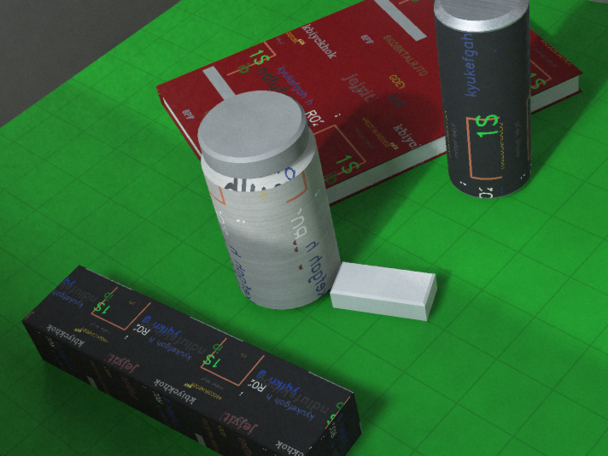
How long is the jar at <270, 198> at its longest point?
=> 5.1 in
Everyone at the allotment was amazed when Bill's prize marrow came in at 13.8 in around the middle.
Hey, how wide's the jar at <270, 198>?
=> 2.4 in
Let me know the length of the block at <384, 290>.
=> 2.3 in
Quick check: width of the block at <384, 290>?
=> 1.1 in
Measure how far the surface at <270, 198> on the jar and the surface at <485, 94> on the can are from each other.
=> 5.6 in
